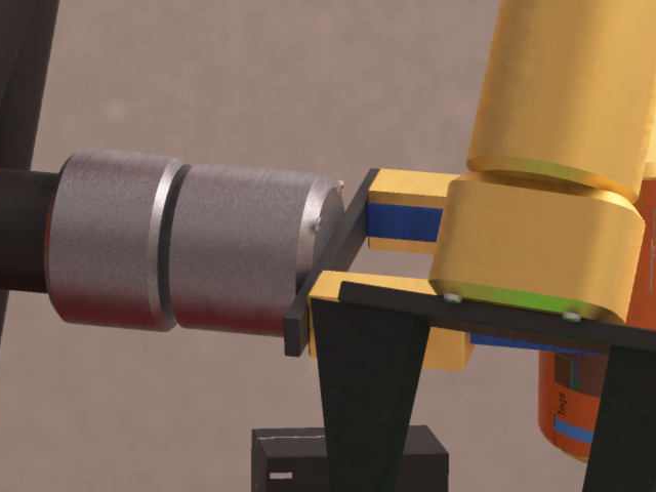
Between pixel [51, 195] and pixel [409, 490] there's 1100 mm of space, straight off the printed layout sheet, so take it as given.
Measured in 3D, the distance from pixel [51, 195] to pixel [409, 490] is 1100 mm.
